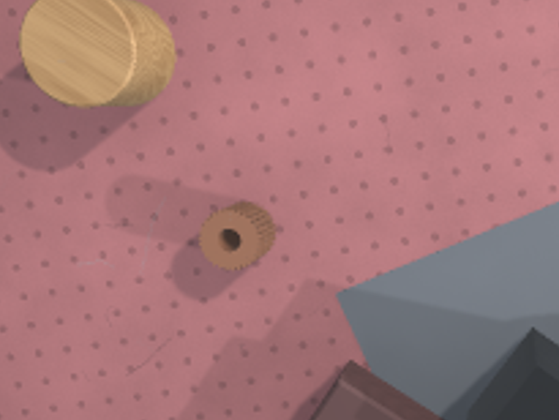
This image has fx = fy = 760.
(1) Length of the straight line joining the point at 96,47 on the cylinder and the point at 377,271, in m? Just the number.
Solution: 0.123
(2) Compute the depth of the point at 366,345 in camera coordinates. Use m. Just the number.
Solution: 0.301
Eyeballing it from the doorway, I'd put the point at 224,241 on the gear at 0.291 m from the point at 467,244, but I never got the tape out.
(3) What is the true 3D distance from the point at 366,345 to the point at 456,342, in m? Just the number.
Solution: 0.035
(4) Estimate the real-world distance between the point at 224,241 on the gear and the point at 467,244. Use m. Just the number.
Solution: 0.09
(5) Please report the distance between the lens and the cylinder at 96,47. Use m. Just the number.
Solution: 0.278
